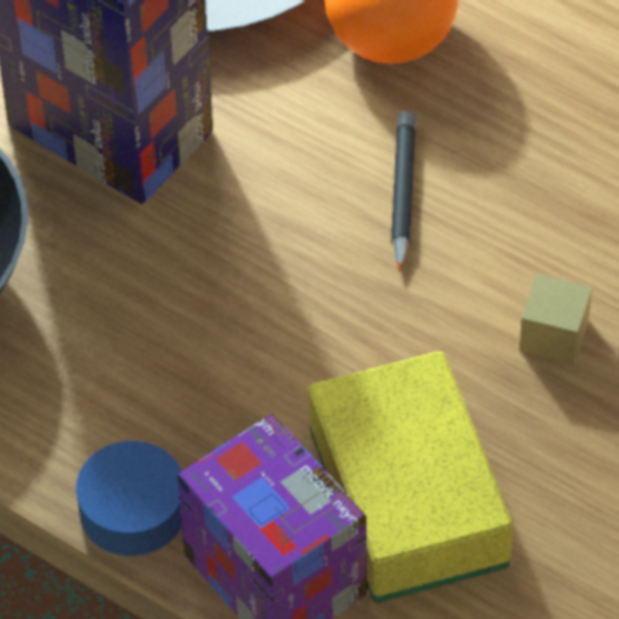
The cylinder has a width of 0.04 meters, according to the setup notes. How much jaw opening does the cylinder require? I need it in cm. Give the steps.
Real span = 4.0 cm, as given
There's nothing to calculate: the width is 4.0 cm.
